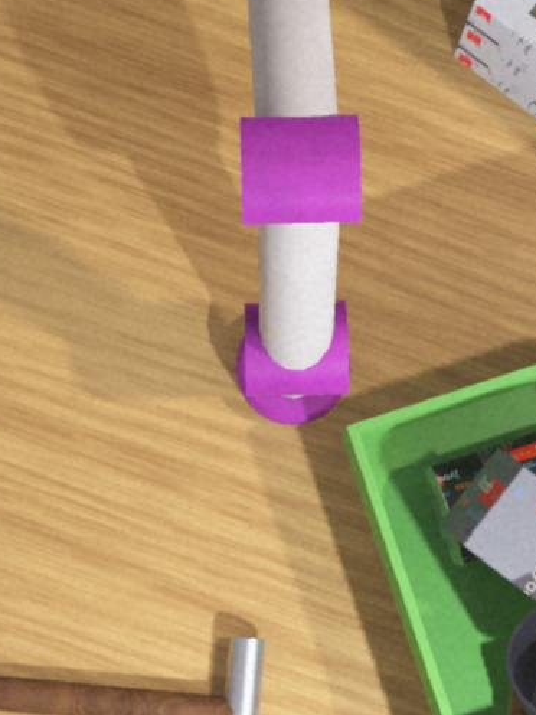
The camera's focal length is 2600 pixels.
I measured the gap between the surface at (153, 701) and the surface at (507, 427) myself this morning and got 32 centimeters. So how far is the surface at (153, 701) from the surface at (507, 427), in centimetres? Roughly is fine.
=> 32
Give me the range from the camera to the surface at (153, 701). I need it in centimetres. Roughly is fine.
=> 184
